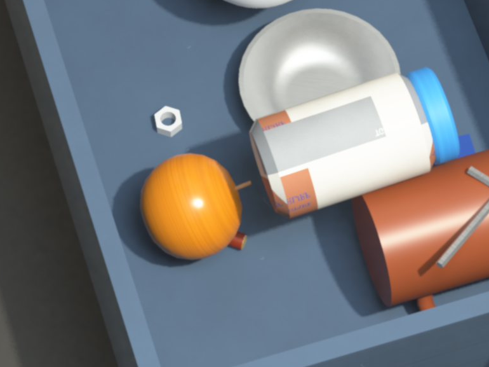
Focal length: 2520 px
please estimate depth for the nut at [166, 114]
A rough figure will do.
Maybe 162 centimetres.
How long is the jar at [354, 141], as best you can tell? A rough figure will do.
Probably 12 centimetres.
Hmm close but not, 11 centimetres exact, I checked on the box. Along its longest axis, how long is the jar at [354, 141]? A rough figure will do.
That's given as 11 centimetres.
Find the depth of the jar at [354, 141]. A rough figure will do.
Depth: 138 centimetres.
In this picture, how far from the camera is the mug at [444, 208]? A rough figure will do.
The depth is 140 centimetres.
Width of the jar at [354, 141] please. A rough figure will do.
6 centimetres wide.
